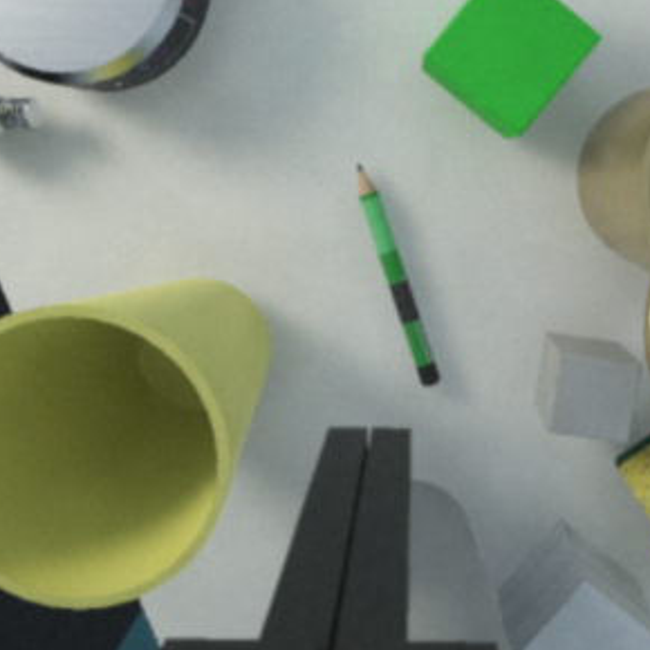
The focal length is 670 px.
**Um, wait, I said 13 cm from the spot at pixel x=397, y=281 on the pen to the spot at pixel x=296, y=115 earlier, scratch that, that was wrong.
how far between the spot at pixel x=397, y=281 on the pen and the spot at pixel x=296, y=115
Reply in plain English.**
Straight-line distance, the spot at pixel x=397, y=281 on the pen to the spot at pixel x=296, y=115: 7.7 cm.

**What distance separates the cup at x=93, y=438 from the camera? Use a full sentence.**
In camera coordinates, the cup at x=93, y=438 has a depth of 25.2 cm.

